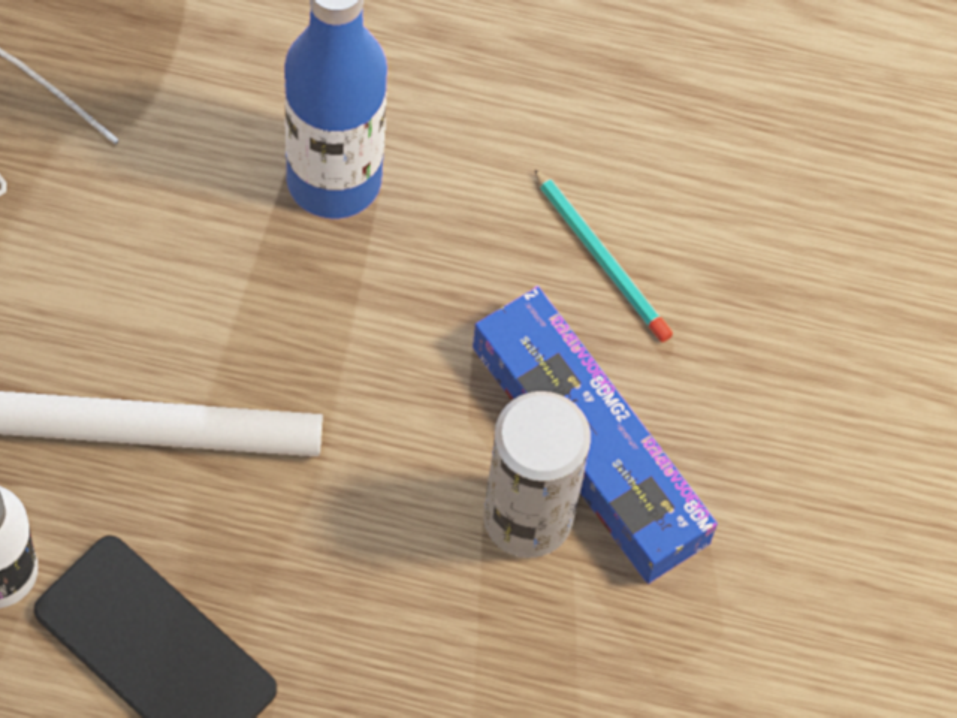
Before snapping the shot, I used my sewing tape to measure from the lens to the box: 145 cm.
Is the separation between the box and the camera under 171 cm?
Yes.
